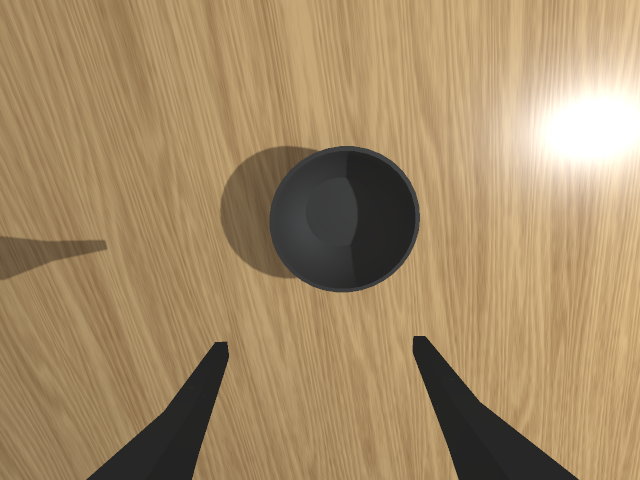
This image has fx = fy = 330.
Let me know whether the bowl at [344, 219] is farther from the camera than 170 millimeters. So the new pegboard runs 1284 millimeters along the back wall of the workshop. Yes
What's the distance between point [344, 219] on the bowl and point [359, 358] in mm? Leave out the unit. 134
